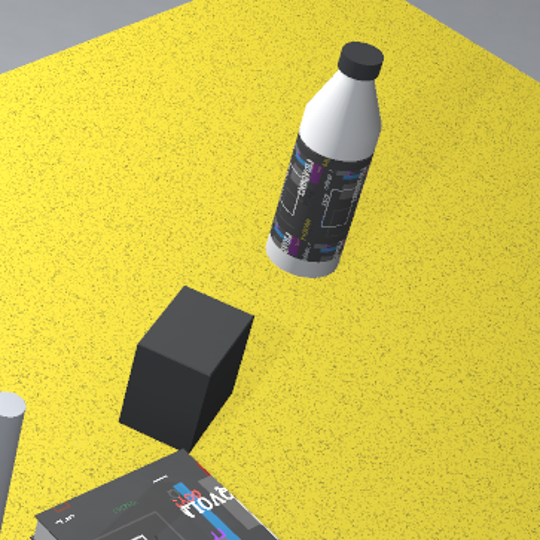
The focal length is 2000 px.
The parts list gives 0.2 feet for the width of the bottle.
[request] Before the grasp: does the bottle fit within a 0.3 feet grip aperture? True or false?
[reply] True
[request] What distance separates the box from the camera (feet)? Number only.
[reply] 4.7
